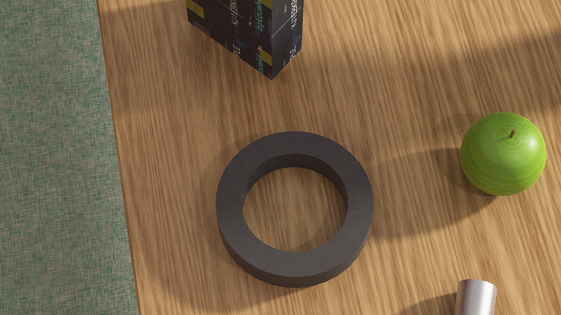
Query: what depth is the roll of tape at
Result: 73.9 cm
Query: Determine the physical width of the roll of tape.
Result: 11.1 cm
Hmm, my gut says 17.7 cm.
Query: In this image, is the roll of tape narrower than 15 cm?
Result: yes
